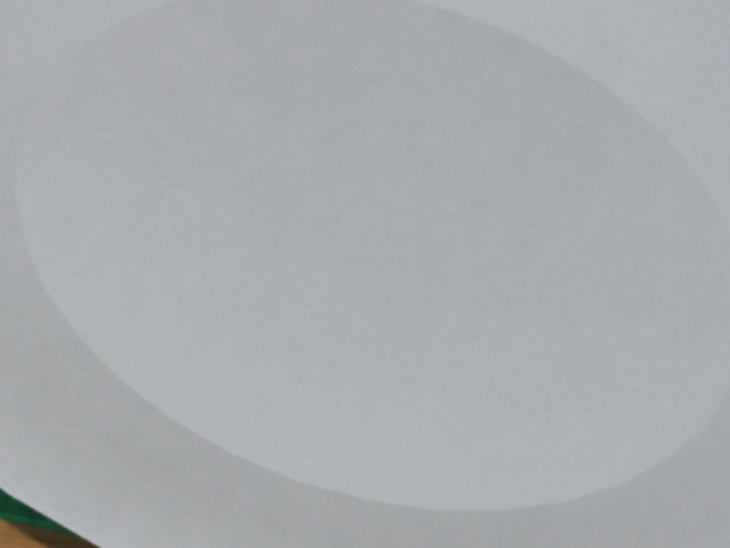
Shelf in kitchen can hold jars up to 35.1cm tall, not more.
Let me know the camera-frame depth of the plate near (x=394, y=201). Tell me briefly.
Maybe 56.2cm.
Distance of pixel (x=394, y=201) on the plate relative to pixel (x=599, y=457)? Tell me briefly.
It's about 6.2cm.
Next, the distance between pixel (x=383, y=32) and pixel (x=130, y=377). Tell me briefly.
approx 10.4cm
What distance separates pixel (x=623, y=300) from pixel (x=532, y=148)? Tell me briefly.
The distance is about 3.8cm.
